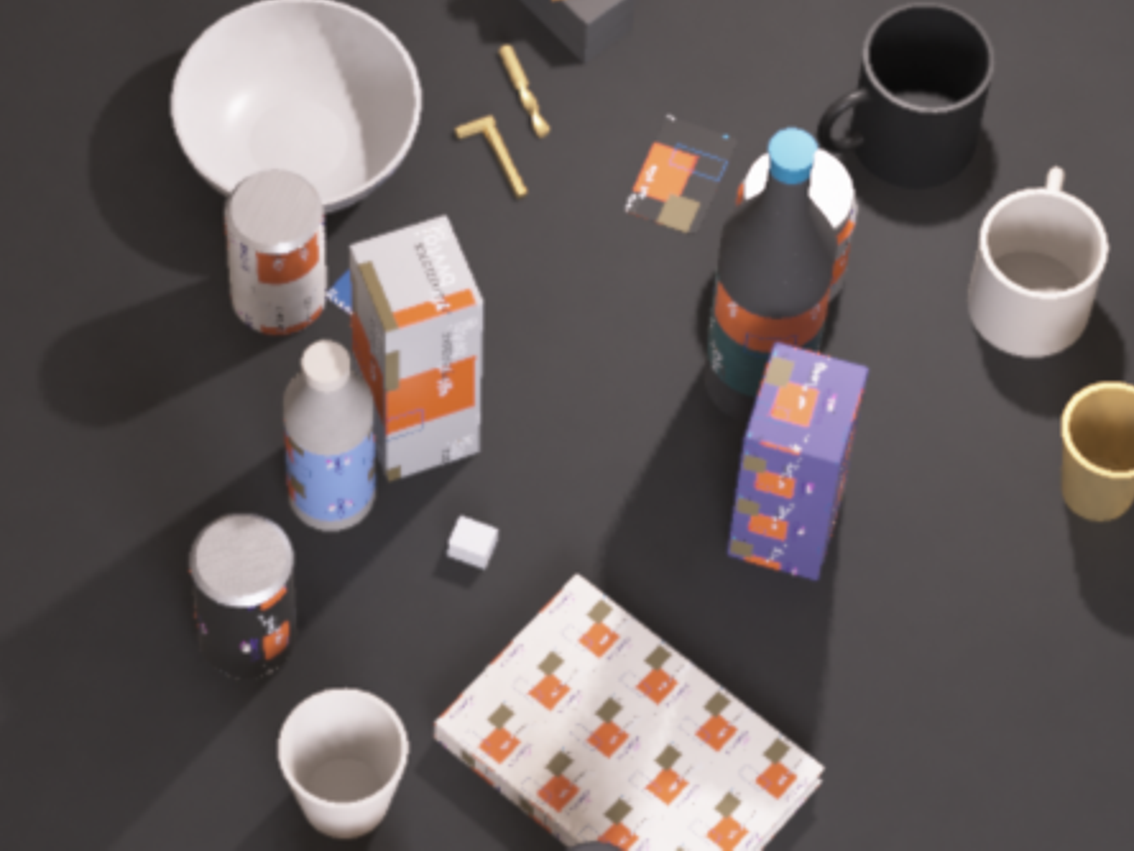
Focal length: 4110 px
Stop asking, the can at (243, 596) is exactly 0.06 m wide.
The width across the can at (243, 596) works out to 0.06 m.
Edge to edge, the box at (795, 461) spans 0.07 m.
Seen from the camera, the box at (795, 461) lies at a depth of 2.53 m.
